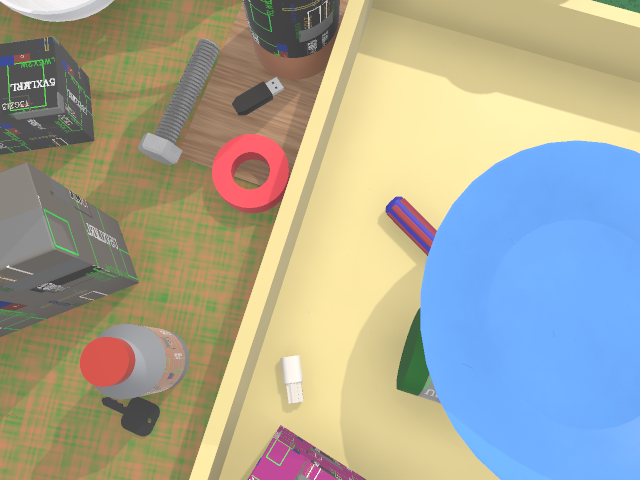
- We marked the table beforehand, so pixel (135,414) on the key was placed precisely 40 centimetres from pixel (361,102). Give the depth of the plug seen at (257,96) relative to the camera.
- 65.8 centimetres
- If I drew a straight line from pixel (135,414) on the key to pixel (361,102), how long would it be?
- 40 centimetres
